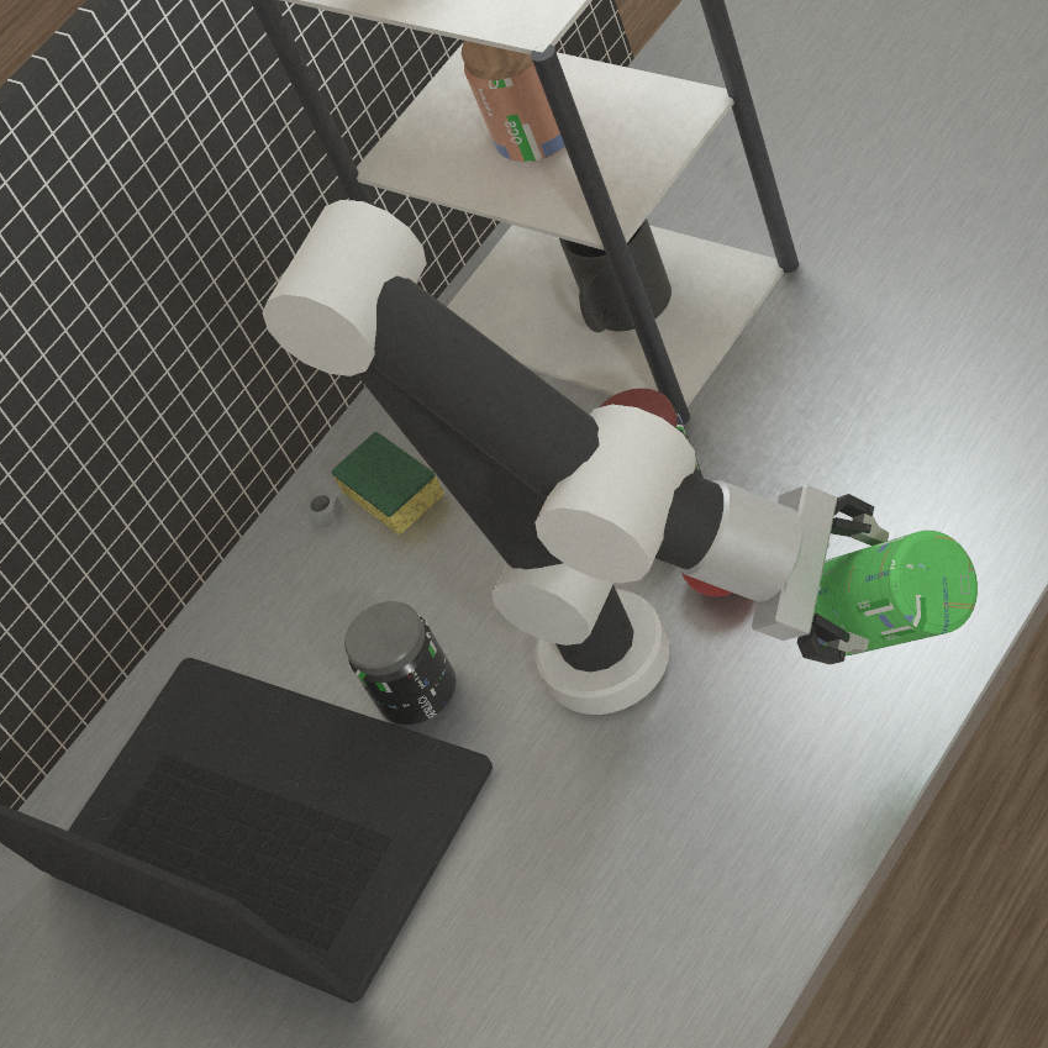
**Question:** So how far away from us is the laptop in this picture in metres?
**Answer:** Maybe 1.82 m.

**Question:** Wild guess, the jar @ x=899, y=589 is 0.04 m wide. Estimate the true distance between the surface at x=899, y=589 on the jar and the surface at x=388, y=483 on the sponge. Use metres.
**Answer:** Roughly 0.66 m.

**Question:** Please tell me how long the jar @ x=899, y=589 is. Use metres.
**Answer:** 0.13 m, roughly.

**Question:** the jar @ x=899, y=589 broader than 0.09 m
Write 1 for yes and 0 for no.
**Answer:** 0

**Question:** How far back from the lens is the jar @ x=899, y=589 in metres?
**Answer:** I'd estimate 1.49 m.

